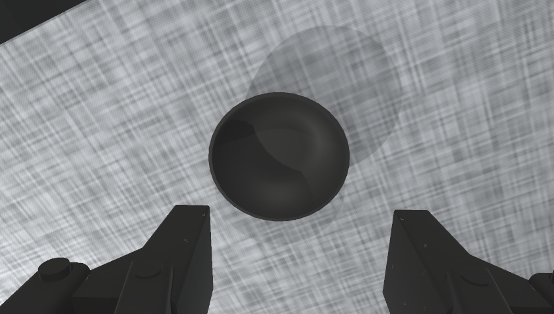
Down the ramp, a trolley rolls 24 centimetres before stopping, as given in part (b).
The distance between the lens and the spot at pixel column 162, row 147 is 37.2 centimetres.
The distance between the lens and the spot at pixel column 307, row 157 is 36.9 centimetres.
